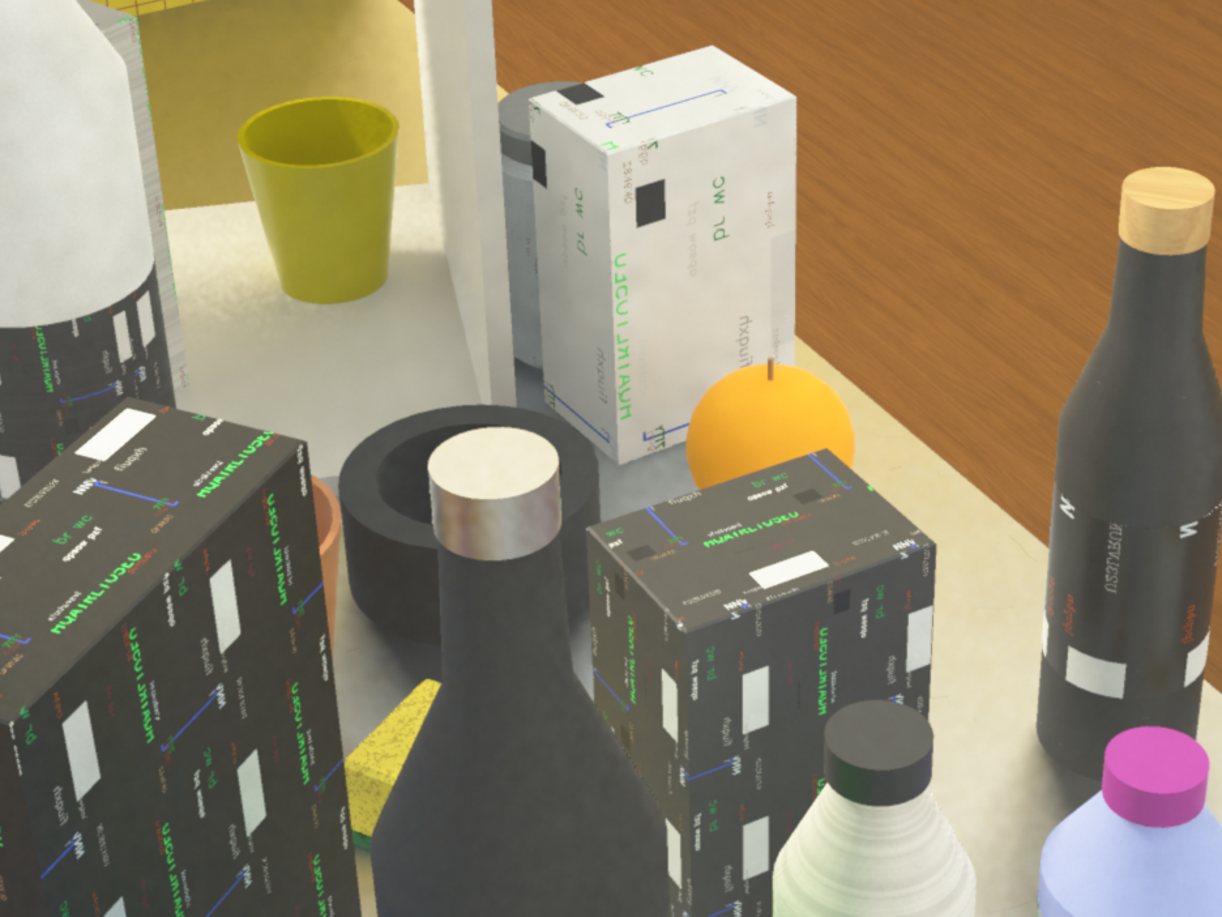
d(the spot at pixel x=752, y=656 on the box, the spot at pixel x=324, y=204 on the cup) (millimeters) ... 482
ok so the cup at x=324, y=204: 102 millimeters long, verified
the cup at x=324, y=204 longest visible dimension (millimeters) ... 102
